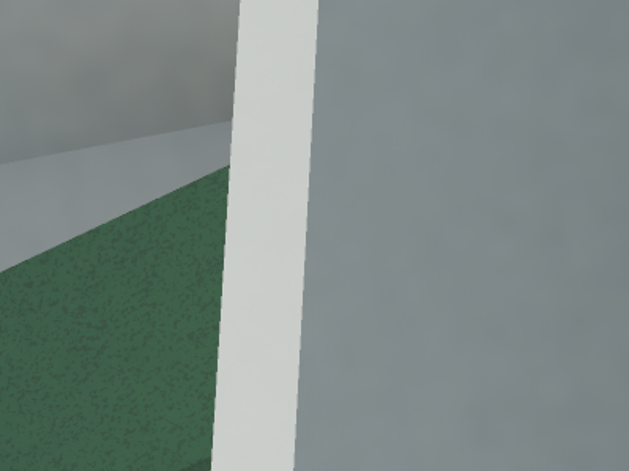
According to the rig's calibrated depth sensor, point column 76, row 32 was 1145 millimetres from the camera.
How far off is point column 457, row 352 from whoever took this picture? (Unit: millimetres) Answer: 923
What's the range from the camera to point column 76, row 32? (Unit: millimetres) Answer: 1145
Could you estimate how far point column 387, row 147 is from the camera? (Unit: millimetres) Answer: 908
